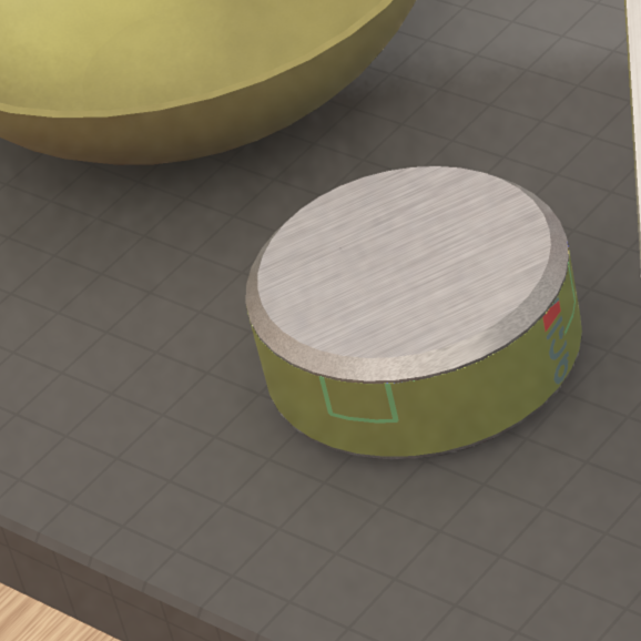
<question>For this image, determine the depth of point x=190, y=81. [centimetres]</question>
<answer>88.7</answer>
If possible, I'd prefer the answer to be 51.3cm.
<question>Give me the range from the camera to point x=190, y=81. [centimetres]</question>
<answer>88.7</answer>
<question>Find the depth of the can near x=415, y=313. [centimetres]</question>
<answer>73.5</answer>
